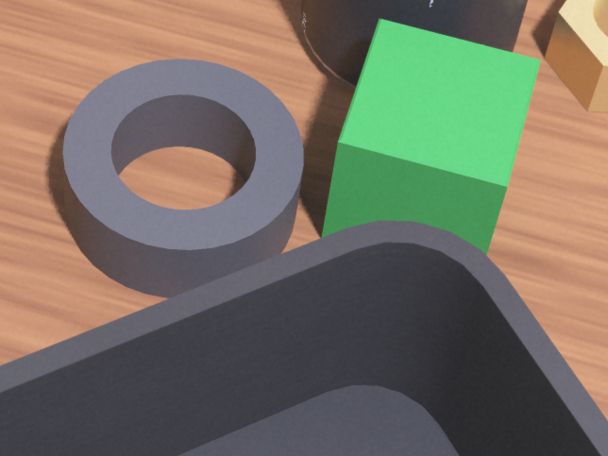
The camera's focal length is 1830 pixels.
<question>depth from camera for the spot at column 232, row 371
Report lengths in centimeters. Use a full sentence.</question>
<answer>The spot at column 232, row 371 is at a depth of 35.9 centimeters.</answer>
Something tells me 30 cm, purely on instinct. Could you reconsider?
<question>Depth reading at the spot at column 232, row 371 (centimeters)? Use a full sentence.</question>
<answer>The camera is separated from the spot at column 232, row 371 by 35.9 centimeters.</answer>
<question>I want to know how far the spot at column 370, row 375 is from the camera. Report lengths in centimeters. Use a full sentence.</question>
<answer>The depth of the spot at column 370, row 375 is 38.7 centimeters.</answer>
